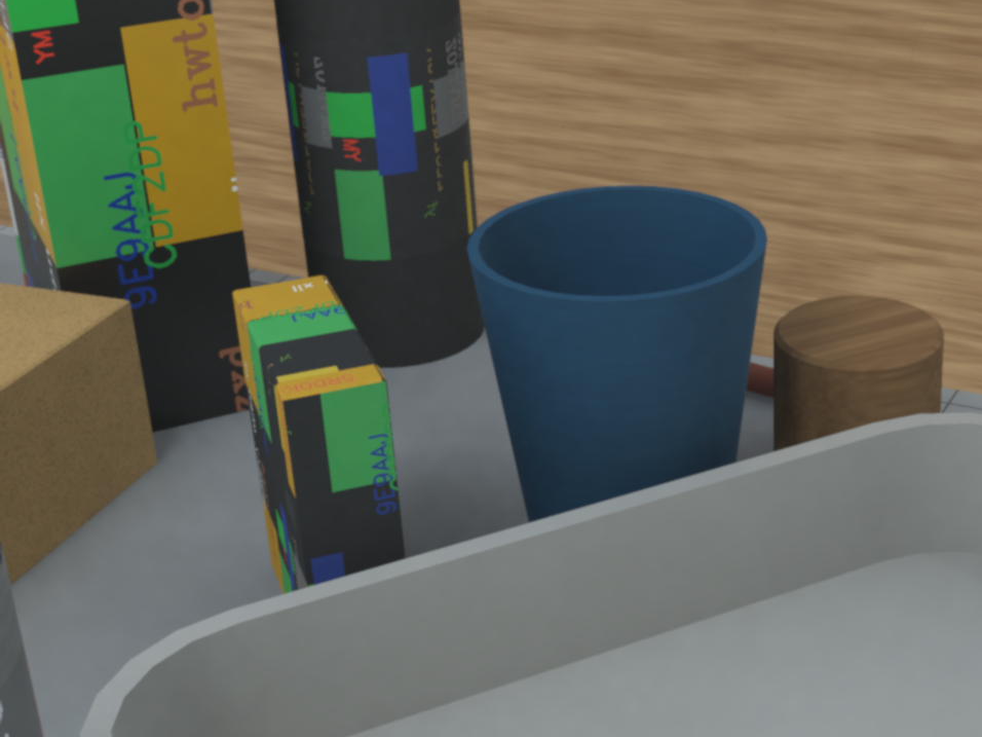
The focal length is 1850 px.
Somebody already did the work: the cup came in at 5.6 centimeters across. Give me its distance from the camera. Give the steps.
Physical size: about 5.6 cm (as stated)
Opposite edges: (494, 368), (757, 309)
Size in pixels = sqrt((757 - 494)^2 + (368 - 309)^2) = 270 px
Distance from the camera = focal length * physical size / size in pixels = 1850 * 5.6 / 270 = 38.4 cm
